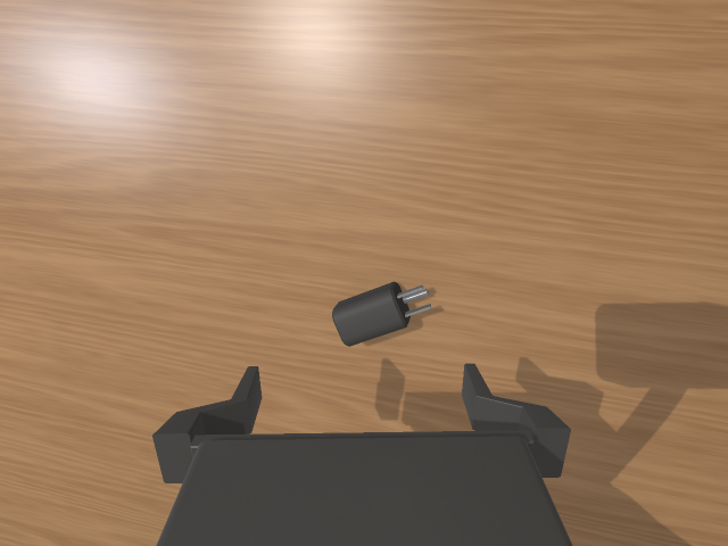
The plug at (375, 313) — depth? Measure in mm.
279
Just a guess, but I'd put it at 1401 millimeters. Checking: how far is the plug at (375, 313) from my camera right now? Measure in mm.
279
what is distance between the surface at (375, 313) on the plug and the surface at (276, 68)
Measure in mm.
163
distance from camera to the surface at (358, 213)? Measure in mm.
296
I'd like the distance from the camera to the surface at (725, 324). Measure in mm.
270
